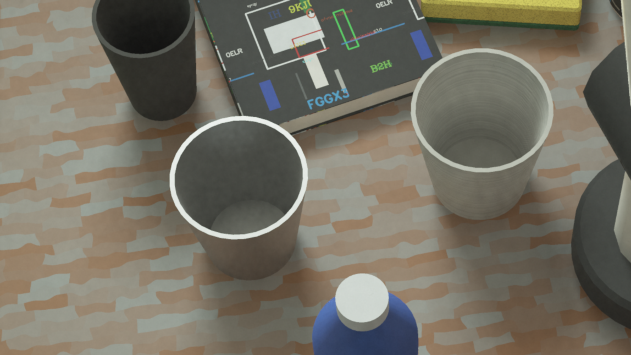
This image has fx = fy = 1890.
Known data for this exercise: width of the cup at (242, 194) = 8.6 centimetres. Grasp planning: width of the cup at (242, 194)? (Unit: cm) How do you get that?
Physical size = 8.6 cm (from the question)
No estimate is needed, so the answer is 8.6 cm.
